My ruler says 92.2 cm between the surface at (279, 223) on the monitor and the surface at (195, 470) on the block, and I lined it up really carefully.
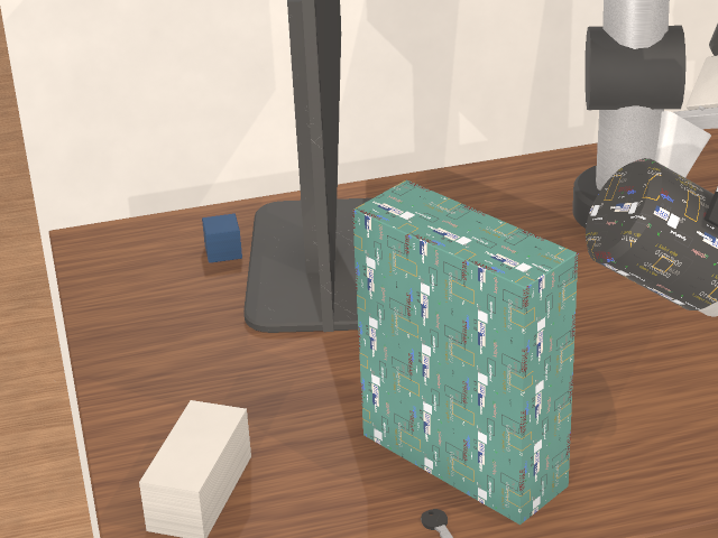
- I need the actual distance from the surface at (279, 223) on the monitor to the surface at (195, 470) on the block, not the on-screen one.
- I'll go with the given 92.2 cm.
